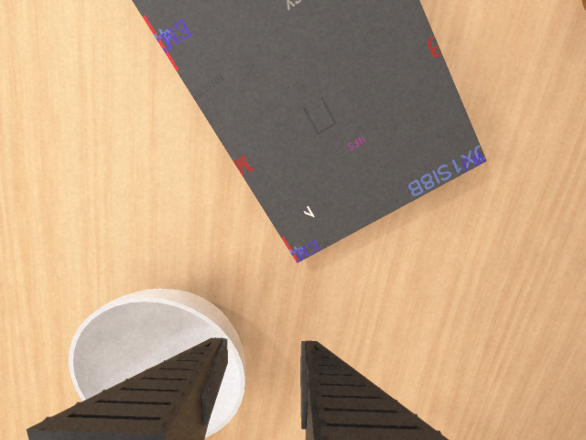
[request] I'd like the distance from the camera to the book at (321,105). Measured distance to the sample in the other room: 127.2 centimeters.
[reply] Around 17.3 centimeters.
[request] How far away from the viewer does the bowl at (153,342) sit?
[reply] 23.3 centimeters.
